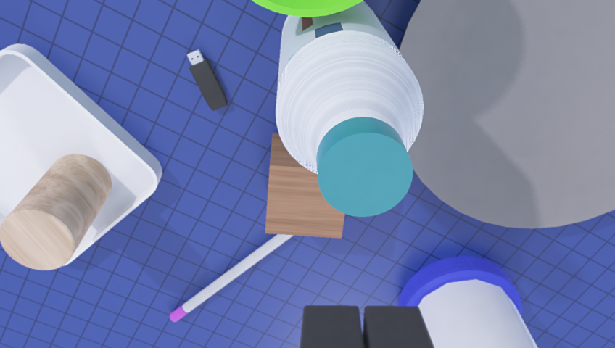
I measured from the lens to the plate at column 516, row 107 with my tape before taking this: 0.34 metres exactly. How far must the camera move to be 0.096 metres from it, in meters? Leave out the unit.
0.244
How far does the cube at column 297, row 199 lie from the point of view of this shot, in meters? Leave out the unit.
0.318
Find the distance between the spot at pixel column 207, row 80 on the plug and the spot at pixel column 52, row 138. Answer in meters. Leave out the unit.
0.108
